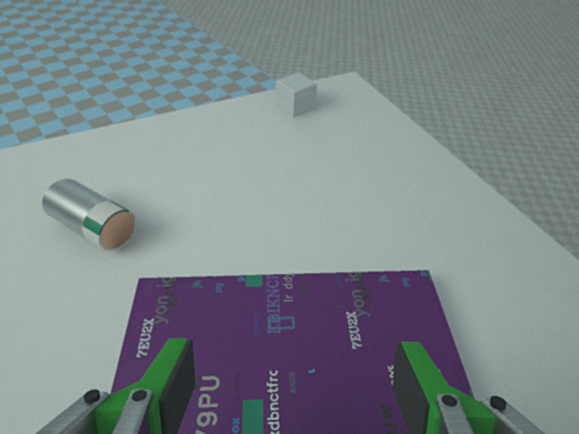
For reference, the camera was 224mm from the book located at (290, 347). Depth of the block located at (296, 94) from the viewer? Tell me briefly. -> Depth: 387mm.
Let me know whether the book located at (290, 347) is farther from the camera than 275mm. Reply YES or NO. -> NO.
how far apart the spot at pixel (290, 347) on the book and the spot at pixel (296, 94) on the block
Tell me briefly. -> Straight line: 260mm.
